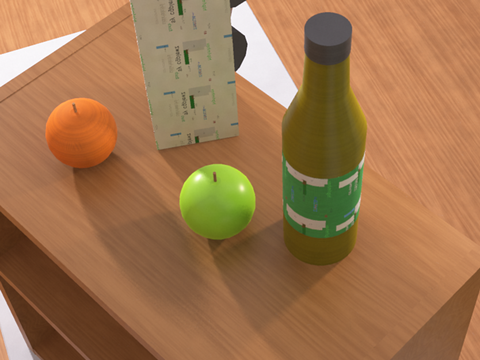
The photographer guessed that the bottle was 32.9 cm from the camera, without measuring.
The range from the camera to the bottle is 64.9 cm.
